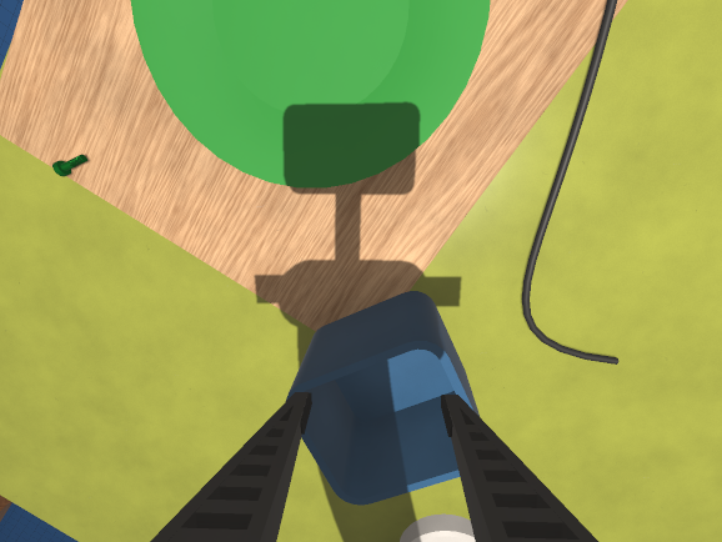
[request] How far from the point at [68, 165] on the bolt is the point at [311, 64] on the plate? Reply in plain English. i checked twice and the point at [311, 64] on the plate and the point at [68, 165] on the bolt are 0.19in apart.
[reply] 0.19in can't be right. It looks like about 7.8in.
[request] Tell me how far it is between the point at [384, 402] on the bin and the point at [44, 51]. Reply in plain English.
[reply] I'd say 14.5in.
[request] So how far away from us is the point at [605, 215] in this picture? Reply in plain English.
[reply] It's roughly 11.1in from the lens.
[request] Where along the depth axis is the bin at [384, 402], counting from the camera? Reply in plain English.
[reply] Its depth is about 13.4in.
